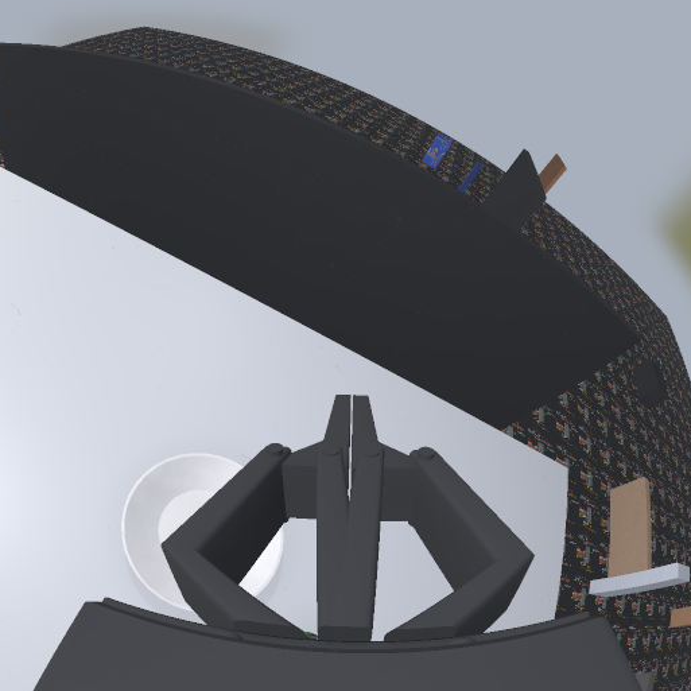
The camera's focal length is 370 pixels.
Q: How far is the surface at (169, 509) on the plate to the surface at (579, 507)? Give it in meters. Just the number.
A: 1.883
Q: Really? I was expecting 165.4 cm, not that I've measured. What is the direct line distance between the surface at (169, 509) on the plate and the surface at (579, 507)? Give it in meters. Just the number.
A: 1.883
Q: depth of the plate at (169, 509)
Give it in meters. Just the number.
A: 0.326
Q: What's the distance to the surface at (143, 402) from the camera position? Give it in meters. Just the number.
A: 0.38
